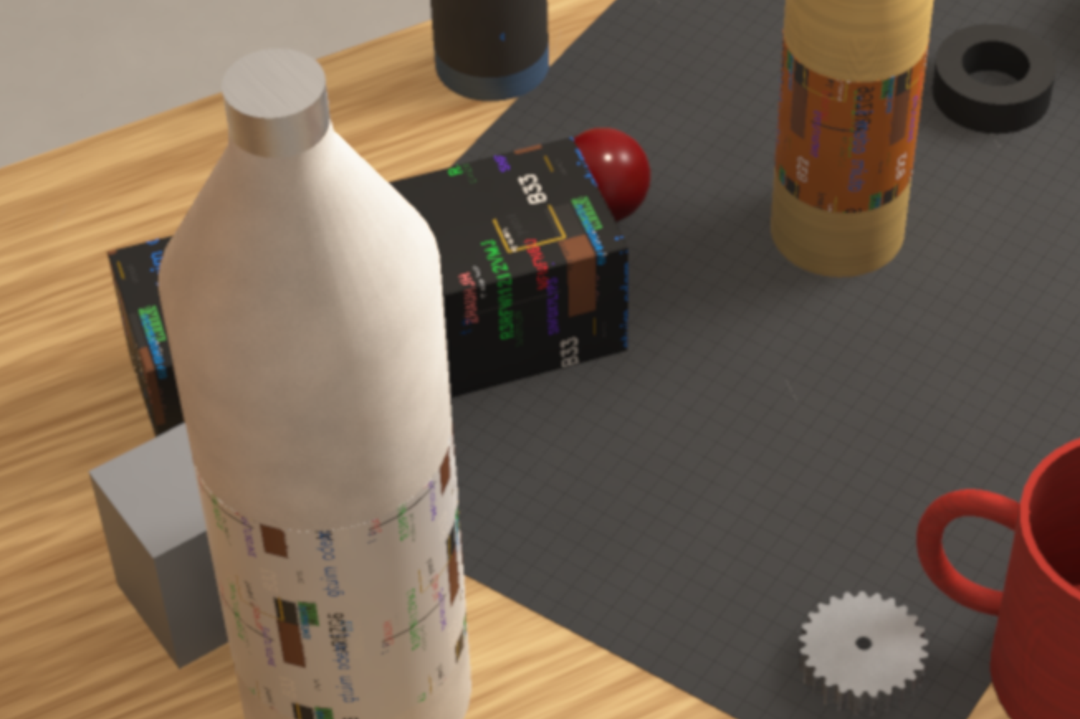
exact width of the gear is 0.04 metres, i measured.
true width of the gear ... 0.04 metres.
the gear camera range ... 0.79 metres.
